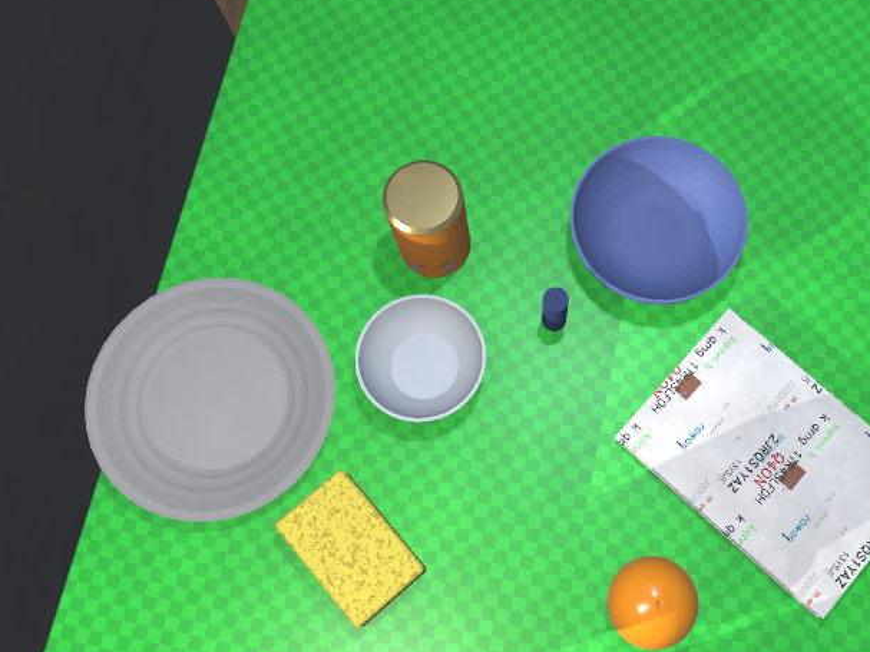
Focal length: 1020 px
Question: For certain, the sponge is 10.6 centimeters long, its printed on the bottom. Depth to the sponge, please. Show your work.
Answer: True size: about 10.6 cm (from the question)
Opposite edges: (308, 497), (393, 600)
Size in the image = sqrt((393 - 308)^2 + (600 - 497)^2) = 134 px
Distance from the camera = focal length * true size / size in the image = 1020 * 10.6 / 134 = 80.7 cm
